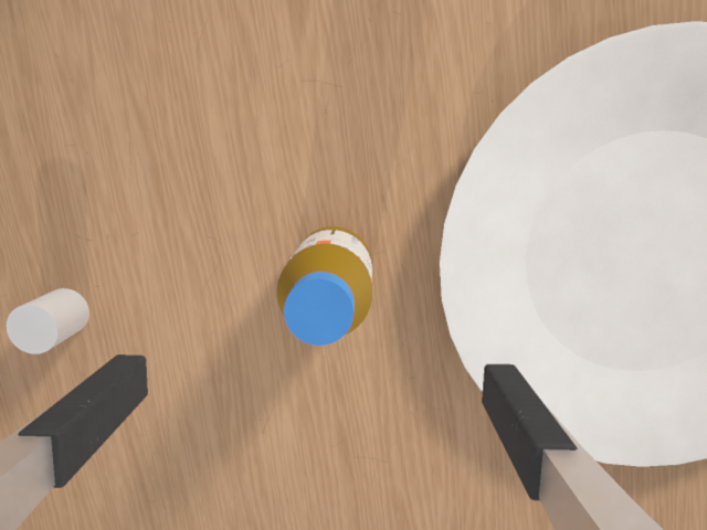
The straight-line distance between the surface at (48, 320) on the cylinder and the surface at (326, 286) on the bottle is 0.18 meters.
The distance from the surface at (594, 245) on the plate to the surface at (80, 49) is 0.32 meters.
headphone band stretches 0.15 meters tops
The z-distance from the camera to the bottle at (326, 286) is 0.23 meters.
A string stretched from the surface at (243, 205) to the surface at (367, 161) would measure 0.08 meters.
